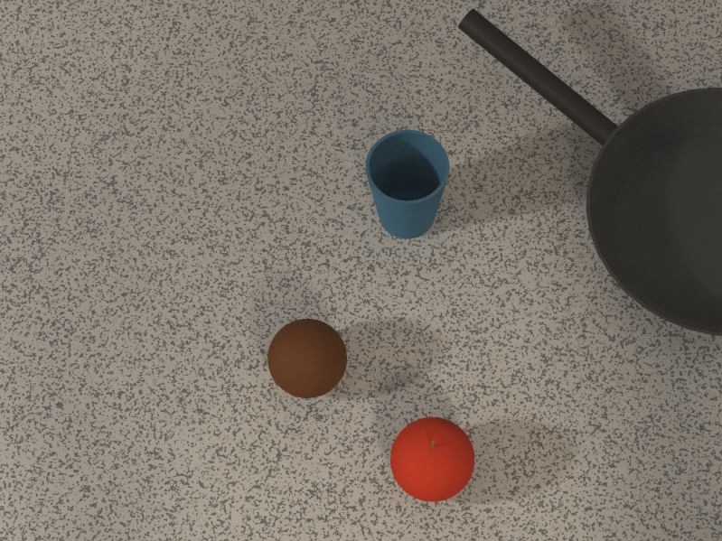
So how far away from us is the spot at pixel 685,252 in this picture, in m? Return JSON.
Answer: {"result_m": 1.73}
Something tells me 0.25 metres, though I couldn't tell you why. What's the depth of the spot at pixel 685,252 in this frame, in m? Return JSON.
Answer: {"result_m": 1.73}
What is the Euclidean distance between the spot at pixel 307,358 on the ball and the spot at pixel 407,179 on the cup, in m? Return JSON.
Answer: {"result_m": 0.21}
